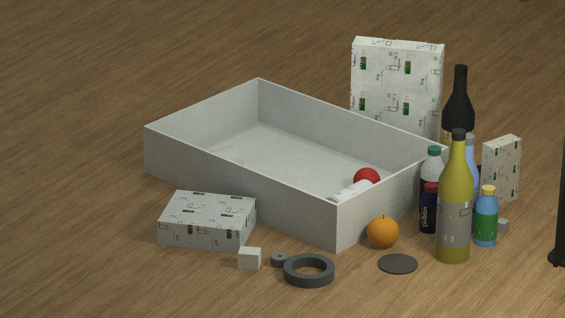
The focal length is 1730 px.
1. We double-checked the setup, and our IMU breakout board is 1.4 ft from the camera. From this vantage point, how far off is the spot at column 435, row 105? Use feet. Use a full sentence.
The camera depth at the spot at column 435, row 105 is 14 ft.
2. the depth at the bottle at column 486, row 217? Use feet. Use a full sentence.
The distance between the lens and the bottle at column 486, row 217 is 12 ft.
